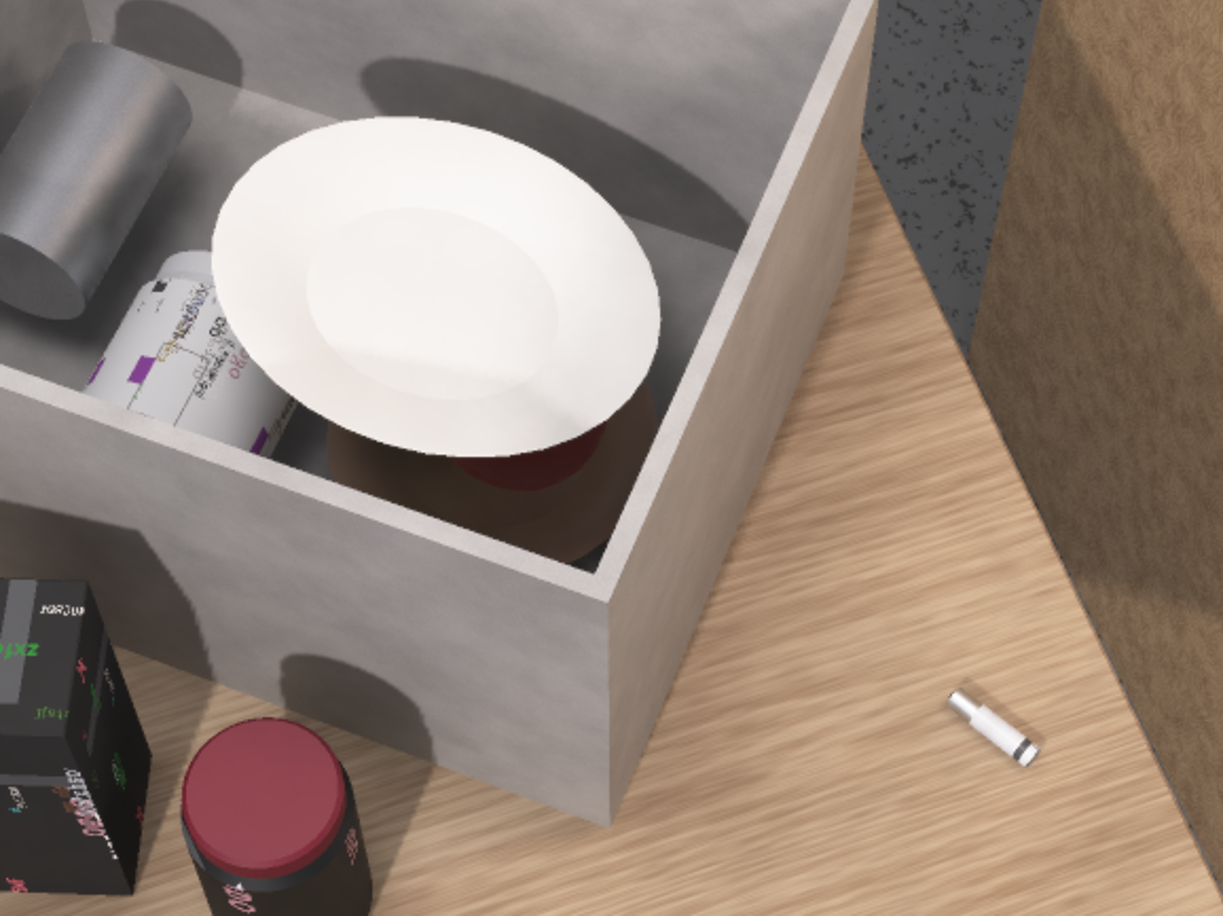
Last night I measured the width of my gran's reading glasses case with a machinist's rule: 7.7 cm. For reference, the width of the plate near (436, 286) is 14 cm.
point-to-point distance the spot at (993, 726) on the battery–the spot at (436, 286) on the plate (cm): 22.8
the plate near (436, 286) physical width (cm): 14
